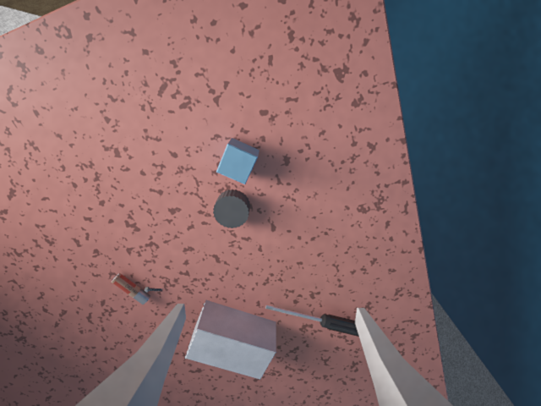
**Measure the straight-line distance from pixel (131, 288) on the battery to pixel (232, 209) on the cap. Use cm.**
18 cm

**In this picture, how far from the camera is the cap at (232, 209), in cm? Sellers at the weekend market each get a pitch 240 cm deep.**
31 cm

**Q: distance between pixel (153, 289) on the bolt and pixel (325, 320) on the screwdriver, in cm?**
23 cm

